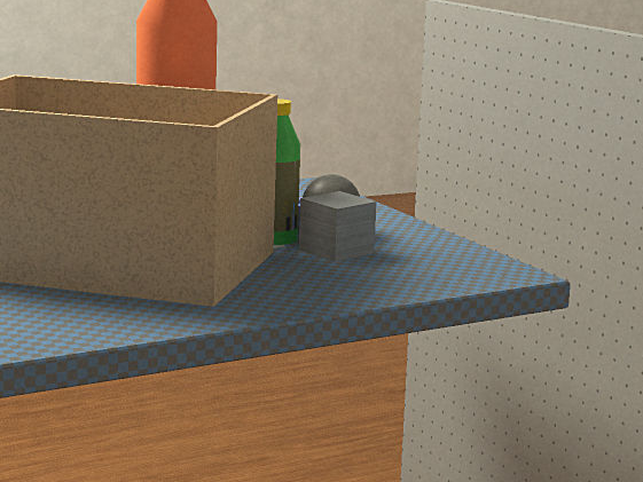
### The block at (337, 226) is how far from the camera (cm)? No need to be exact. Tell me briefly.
It's 146 centimetres away.

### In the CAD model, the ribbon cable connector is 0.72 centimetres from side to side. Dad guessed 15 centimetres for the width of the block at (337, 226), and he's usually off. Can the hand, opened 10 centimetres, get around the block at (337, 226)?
yes

